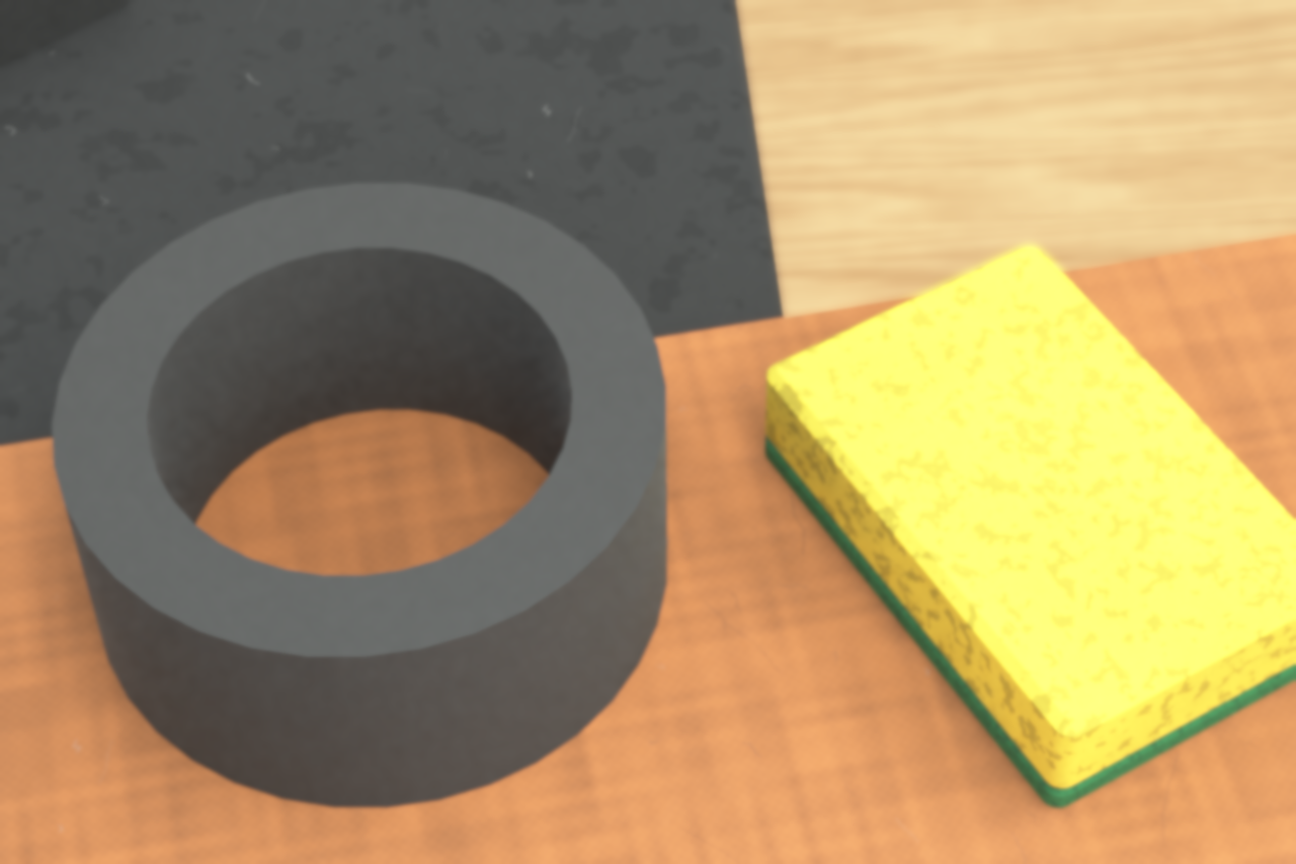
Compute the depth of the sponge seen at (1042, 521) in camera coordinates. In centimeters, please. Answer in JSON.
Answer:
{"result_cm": 53}
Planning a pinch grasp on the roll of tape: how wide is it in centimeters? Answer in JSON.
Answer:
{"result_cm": 11}
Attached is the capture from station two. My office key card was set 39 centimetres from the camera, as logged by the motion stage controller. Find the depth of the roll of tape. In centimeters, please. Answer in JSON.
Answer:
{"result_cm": 56}
